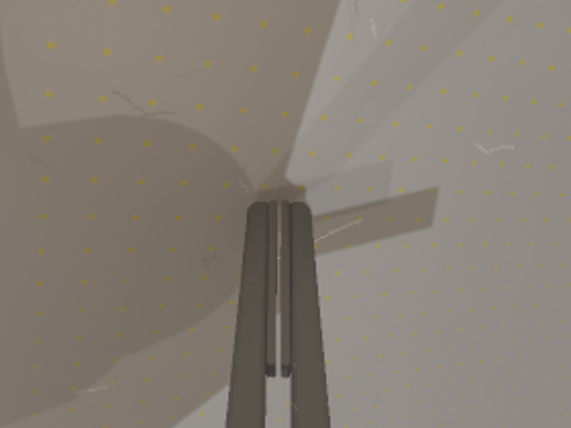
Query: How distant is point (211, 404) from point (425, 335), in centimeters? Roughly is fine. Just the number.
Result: 7
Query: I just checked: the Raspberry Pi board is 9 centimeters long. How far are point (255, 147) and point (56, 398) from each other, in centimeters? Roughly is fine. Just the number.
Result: 9
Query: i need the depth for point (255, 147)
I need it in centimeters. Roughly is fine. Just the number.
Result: 12
